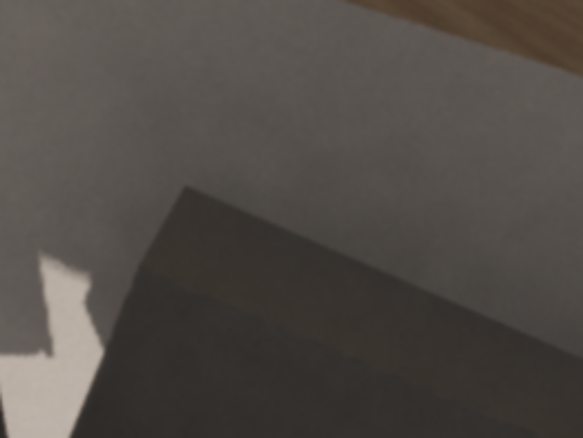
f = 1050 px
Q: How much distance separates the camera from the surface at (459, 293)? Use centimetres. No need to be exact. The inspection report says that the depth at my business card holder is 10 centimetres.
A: About 13 centimetres
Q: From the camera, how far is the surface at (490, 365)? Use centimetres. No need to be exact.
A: About 12 centimetres
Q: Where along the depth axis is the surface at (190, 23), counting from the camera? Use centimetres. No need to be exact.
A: About 12 centimetres
